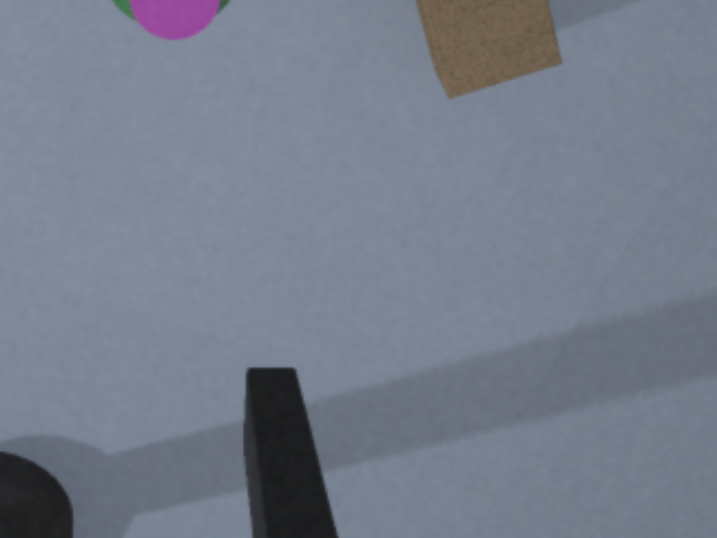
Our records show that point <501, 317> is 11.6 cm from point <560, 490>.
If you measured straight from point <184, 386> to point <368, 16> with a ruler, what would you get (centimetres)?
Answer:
Roughly 20.9 cm.
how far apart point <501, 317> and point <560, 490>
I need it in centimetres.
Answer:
11.6 cm.
